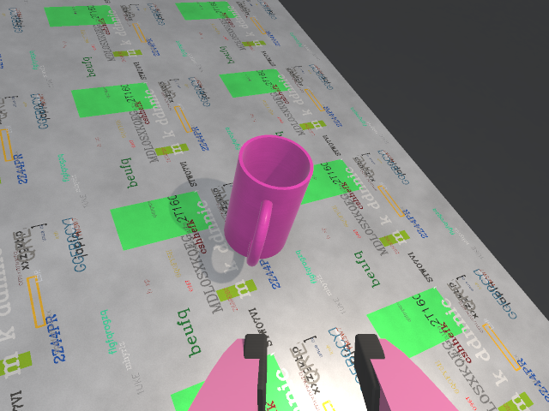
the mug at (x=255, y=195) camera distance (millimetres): 376
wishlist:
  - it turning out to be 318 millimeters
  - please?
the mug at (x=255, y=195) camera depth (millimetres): 376
